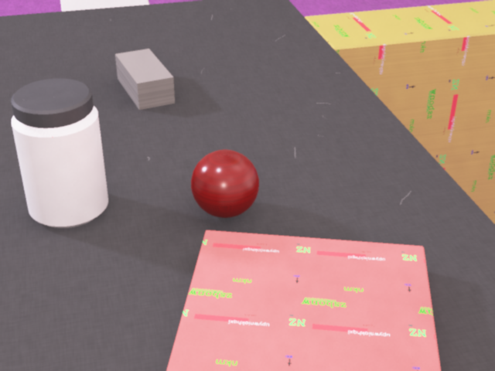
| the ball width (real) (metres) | 0.055 |
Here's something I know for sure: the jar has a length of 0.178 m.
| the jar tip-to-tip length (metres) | 0.178 |
